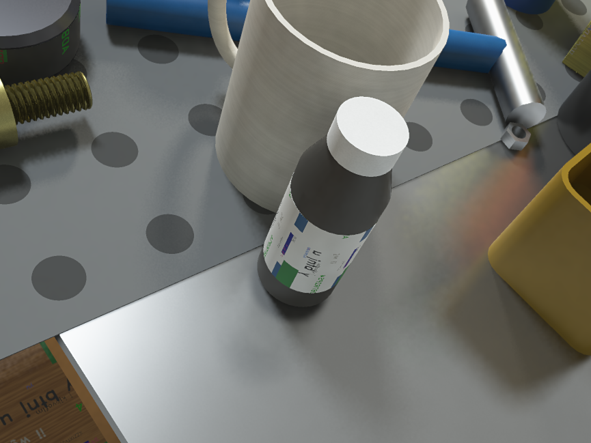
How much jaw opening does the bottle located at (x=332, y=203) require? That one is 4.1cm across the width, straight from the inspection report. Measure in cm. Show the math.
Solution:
True size = 4.1 cm (your figure)
Answer: 4.1 cm
